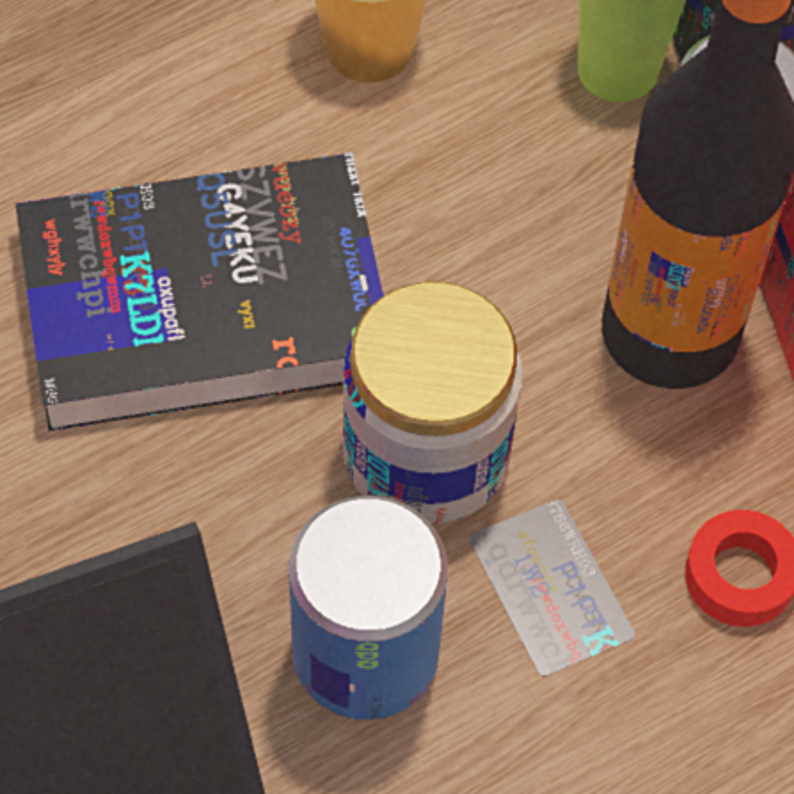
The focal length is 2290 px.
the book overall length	186 millimeters
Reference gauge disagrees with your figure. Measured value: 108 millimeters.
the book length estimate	108 millimeters
